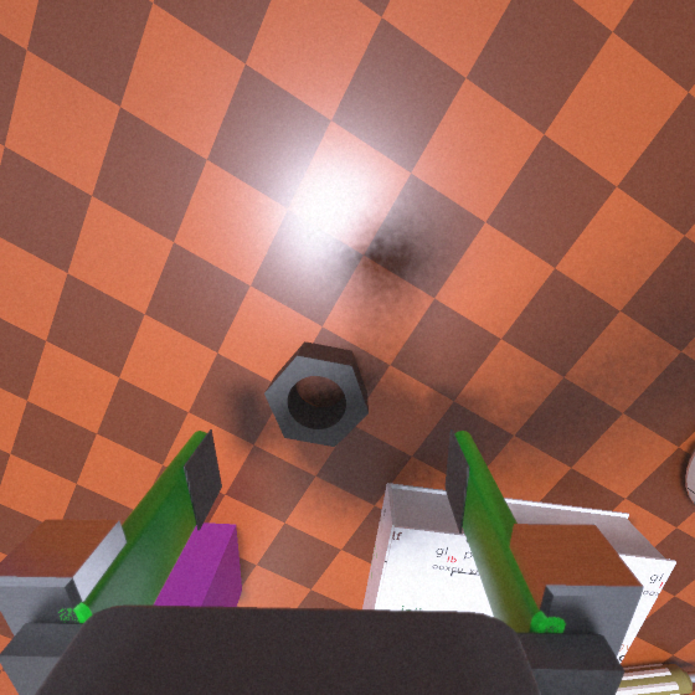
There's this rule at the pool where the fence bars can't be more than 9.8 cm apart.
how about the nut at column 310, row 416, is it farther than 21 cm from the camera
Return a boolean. false
